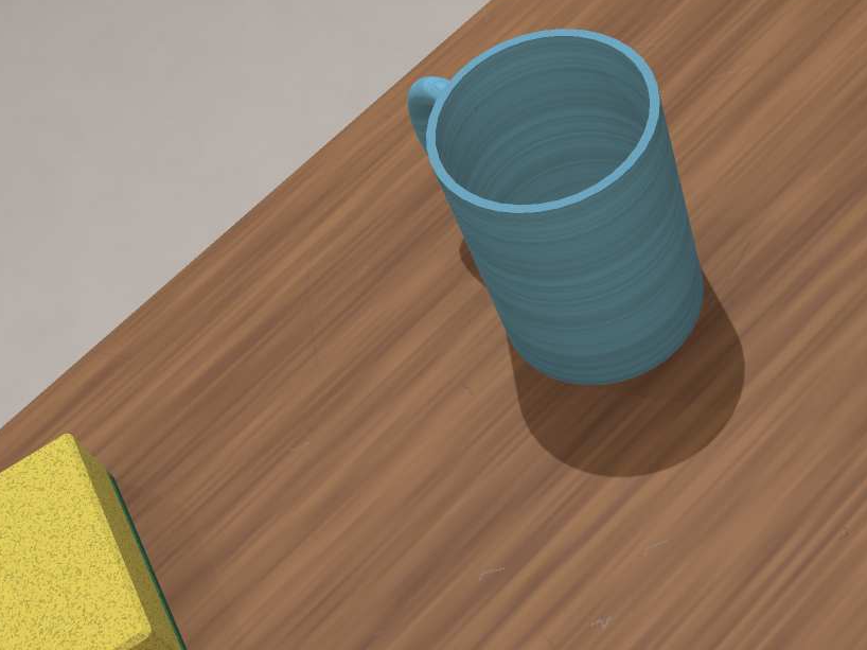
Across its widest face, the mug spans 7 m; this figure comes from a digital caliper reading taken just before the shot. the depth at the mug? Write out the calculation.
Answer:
7 m can't be right, so I'll go by the picture.
Actual size ~ 7.0 cm
Edge pixels: (470, 252), (675, 162)
Size in the image = sqrt((675 - 470)**2 + (252 - 162)**2) = 224 px
Focal length ~ 1450 px
Depth = focal length * actual size / size in the image = 1450 * 7.0 / 224 = 45.3 cm
